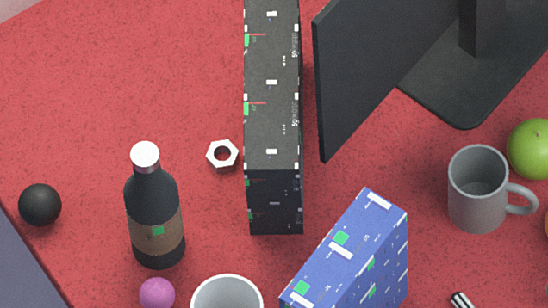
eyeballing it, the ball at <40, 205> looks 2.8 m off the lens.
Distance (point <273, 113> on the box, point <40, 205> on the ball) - 0.29 m.
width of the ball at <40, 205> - 0.05 m.
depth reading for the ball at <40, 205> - 4.35 m.
